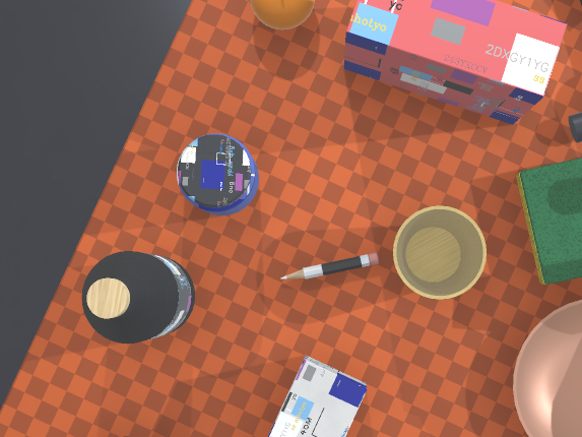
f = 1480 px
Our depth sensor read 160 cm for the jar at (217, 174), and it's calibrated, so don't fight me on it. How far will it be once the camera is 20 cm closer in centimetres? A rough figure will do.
140 cm
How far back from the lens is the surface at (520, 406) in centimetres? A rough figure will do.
167 cm
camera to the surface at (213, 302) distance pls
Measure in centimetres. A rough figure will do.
172 cm
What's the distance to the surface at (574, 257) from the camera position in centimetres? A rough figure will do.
167 cm
